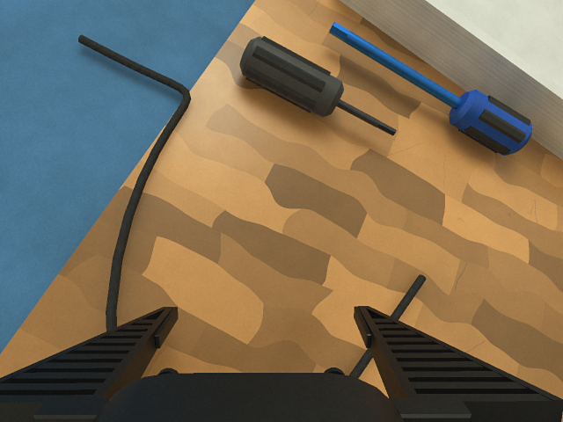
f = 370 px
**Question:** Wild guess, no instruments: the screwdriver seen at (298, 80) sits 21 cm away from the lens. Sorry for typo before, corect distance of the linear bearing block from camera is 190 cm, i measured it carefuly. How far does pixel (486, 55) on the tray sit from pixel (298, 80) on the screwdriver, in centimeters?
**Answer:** approx. 11 cm

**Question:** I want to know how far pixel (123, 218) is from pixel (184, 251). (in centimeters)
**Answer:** approx. 3 cm

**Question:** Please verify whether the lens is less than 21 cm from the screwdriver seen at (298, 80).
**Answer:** yes

